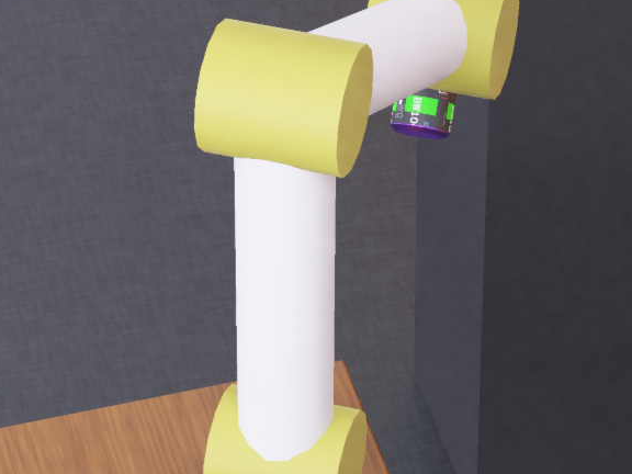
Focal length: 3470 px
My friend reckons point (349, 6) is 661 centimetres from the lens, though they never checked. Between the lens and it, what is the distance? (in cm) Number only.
488
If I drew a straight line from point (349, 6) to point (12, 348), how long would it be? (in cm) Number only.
81
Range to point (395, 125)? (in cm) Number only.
304
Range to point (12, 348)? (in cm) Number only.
438
